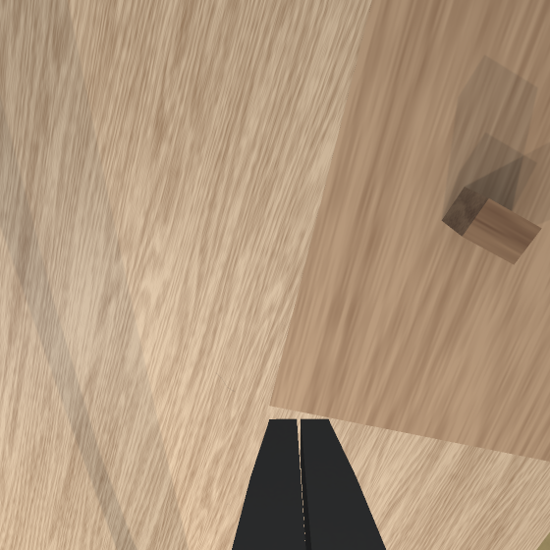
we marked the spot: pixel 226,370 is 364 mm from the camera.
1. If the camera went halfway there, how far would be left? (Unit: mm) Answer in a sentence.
That would be 182 mm.
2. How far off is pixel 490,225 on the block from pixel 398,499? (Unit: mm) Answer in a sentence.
The straight-line distance between pixel 490,225 on the block and pixel 398,499 is 266 mm.
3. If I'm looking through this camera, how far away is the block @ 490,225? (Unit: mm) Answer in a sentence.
The camera is separated from the block @ 490,225 by 275 mm.
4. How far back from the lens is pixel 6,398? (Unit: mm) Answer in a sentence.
The camera is separated from pixel 6,398 by 380 mm.
